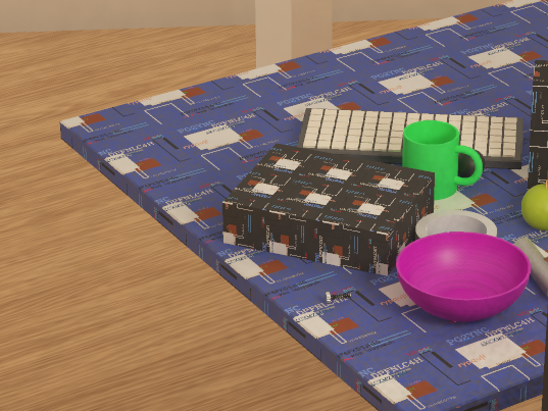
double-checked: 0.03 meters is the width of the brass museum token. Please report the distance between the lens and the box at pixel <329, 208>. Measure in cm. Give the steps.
Actual size ≈ 23.0 cm
Endpoints: (233, 191), (415, 225)
Size in pixels = √((415 − 233)² + (225 − 191)²) = 185 px
Focal length ≈ 2160 px
Depth = focal length × actual size ÷ size in pixels = 2160 × 23.0 ÷ 185 = 268.5 cm
